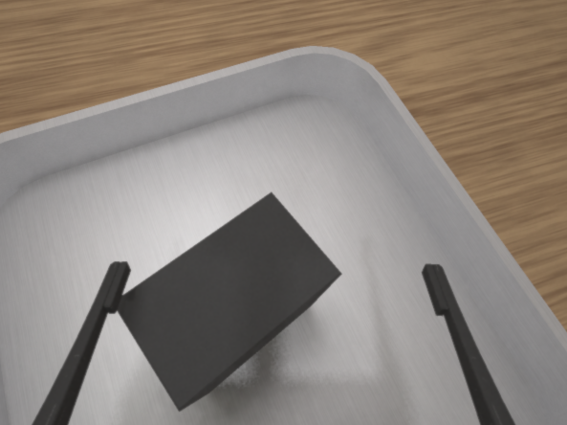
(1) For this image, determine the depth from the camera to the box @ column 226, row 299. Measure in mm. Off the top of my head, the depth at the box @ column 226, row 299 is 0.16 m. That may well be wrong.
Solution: 137mm
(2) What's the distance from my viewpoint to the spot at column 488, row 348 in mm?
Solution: 224mm
